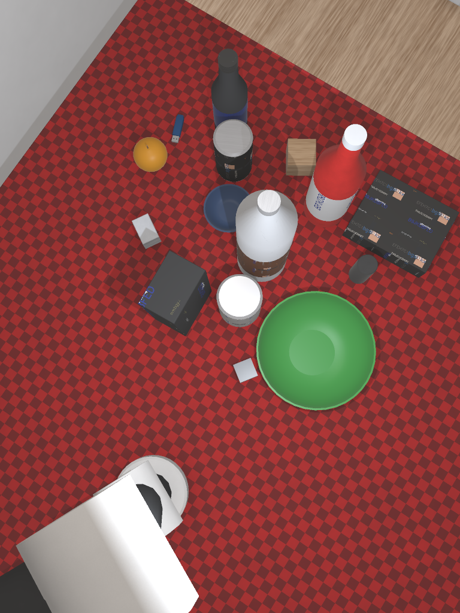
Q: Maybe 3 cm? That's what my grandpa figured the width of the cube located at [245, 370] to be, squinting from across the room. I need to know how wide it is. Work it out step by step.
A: Depth ~ 100.2 cm
Endpoints: (236, 374), (254, 366)
Apparent size = sqrt((254 - 236)**2 + (374 - 366)**2) = 20 px
Focal length ~ 590 px
True size = depth * apparent size / focal length = 100.2 * 20 / 590 = 3.4 cm
